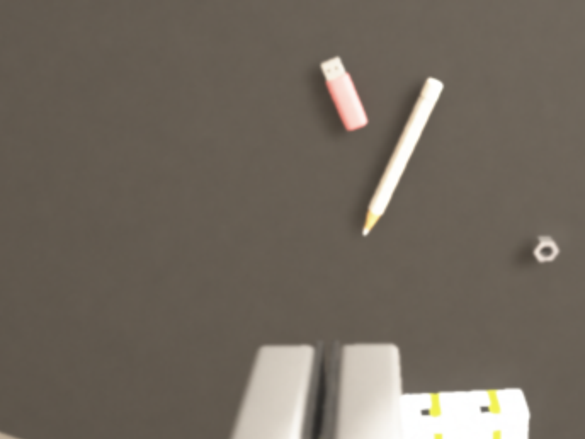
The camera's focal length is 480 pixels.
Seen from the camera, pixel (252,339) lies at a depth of 43 cm.
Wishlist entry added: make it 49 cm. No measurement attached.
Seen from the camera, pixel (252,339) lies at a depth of 43 cm.
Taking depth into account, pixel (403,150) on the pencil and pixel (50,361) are 36 cm apart.
